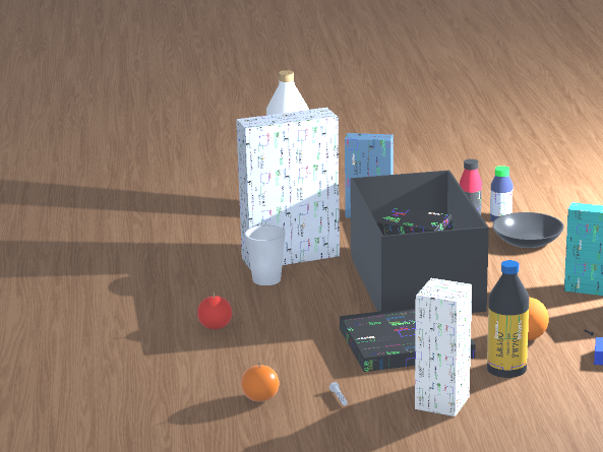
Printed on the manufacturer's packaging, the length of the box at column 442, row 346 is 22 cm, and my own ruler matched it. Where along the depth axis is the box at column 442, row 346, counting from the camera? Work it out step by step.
True span = 22.0 cm (your figure)
Opposite edges: (441, 413), (444, 280)
Span in the image = sqrt((444 - 441)^2 + (413 - 280)^2) = 133 px
Focal length ≈ 1720 px
Depth = focal length * true span / span in the image = 1720 * 22.0 / 133 = 284.5 cm
